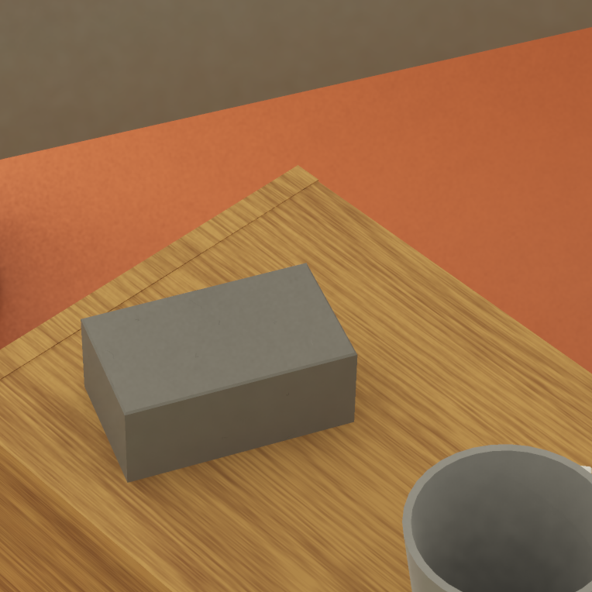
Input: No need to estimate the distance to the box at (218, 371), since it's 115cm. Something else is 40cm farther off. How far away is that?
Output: That would be 155cm.
